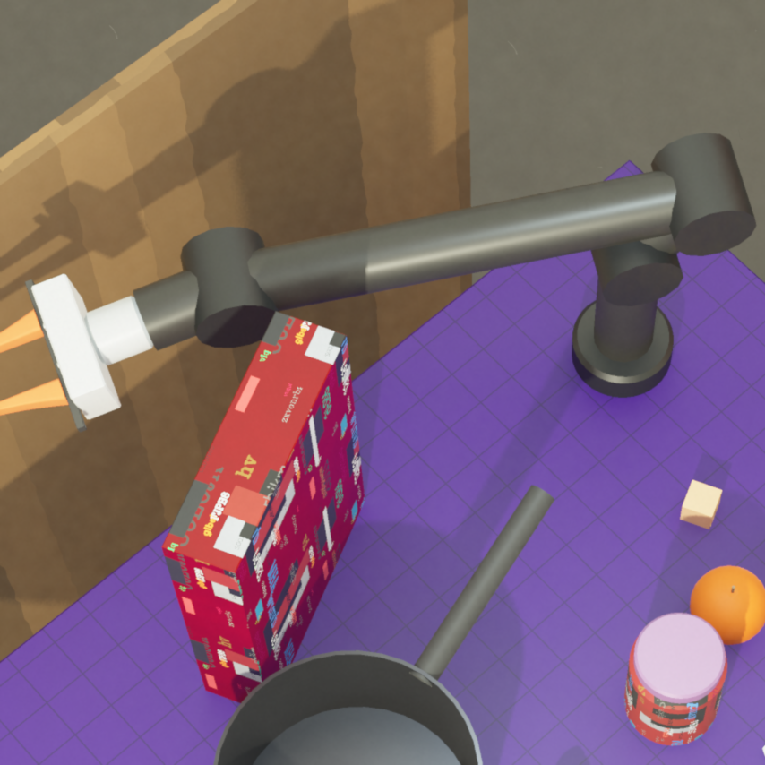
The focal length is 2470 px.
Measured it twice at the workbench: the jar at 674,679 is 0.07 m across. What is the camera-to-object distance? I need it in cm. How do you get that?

Physical size ≈ 7.0 cm, as given
Edge pixels: (628, 668), (722, 689)
Size in pixels = sqrt((722 - 628)^2 + (689 - 668)^2) = 96 px
Distance = focal length * physical size / size in pixels = 2470 * 7.0 / 96 = 180.1 cm
